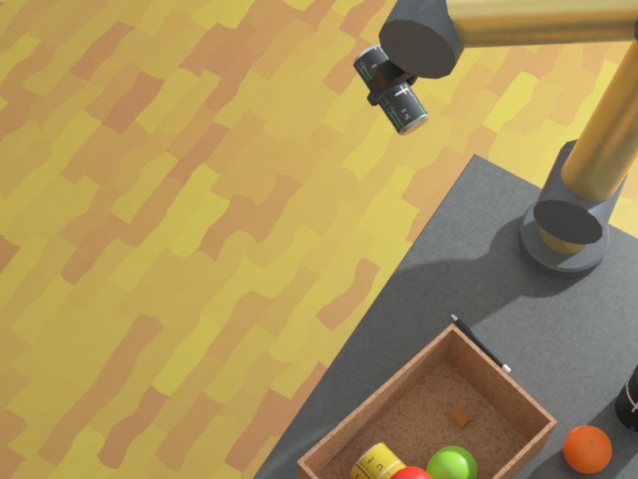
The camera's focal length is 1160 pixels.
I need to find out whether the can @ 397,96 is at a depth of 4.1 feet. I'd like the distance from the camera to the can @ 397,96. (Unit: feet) about 5.6 feet
